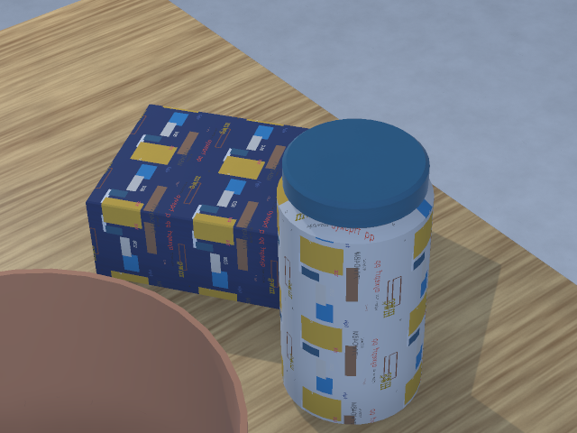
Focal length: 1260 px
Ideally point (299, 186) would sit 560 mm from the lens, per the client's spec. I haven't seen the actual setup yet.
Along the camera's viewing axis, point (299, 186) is 570 mm out.
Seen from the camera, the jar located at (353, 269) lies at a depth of 579 mm.
